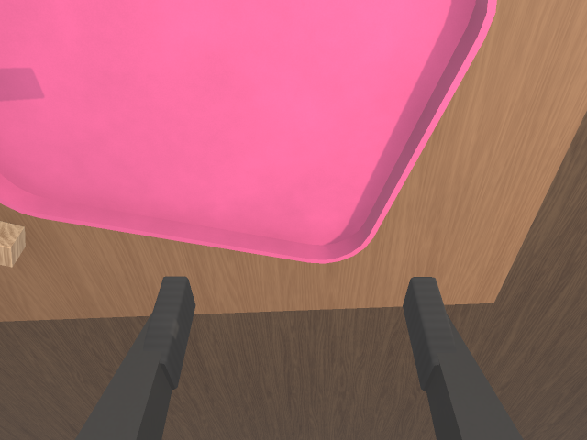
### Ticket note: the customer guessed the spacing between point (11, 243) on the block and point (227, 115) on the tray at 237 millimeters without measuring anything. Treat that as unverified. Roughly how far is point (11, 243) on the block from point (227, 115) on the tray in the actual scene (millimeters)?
About 206 millimeters apart.

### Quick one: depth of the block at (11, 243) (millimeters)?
Approximately 325 millimeters.

